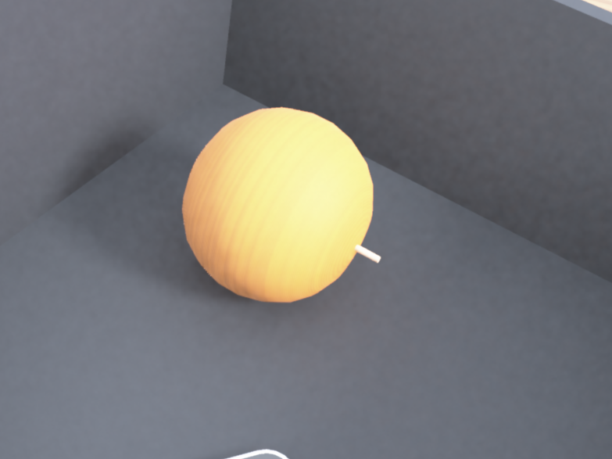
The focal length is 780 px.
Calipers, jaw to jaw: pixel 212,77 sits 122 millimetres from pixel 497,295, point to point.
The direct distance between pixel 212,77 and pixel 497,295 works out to 122 millimetres.
